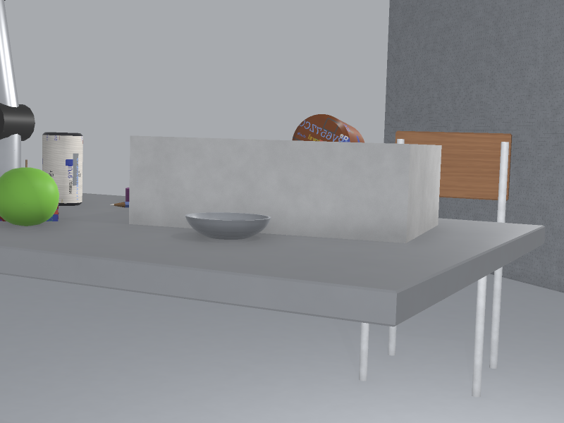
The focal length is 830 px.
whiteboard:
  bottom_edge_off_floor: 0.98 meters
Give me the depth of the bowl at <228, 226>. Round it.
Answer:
Approximately 0.96 meters
